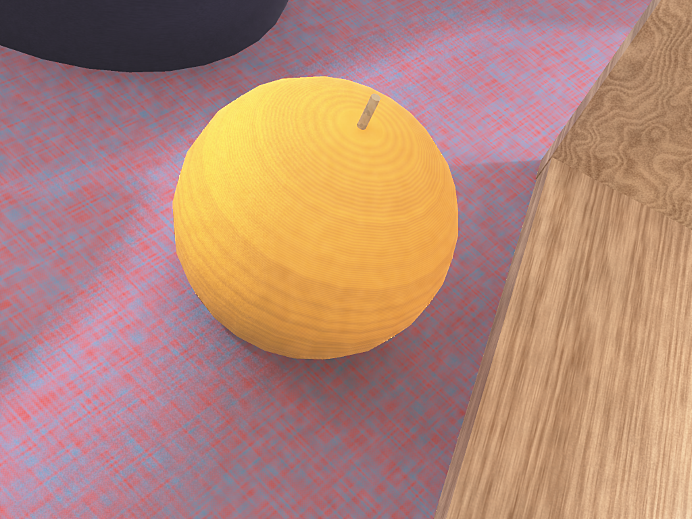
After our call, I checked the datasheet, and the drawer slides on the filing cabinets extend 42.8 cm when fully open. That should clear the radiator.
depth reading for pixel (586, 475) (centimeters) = 29.6
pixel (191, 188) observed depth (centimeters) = 26.6
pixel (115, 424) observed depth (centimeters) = 26.9
